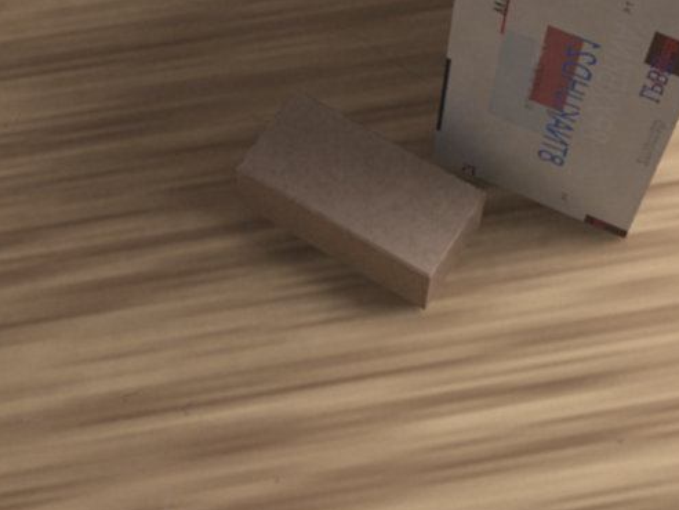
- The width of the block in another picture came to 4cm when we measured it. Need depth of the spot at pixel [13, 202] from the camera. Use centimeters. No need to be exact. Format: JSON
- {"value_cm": 44}
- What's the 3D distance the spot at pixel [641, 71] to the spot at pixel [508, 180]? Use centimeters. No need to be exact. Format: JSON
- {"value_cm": 8}
